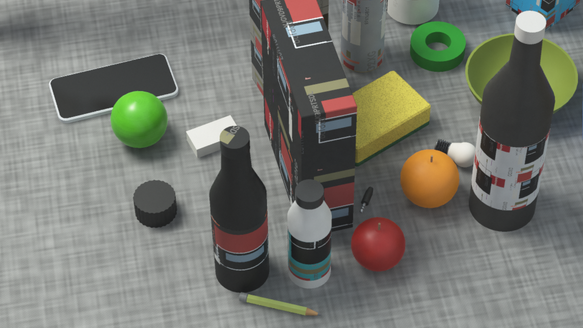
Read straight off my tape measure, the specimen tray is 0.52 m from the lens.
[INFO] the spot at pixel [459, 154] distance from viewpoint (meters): 1.81
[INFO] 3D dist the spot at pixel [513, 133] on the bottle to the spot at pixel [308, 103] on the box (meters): 0.22
